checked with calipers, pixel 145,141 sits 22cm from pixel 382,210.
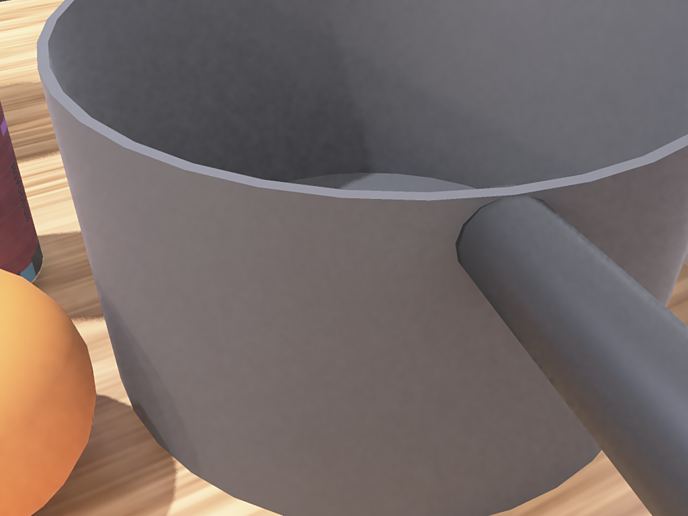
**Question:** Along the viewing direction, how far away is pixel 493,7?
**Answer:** That's 42.1cm.

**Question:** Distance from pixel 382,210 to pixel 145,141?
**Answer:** 22cm

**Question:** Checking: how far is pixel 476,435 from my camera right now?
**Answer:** 27.3cm from the camera.

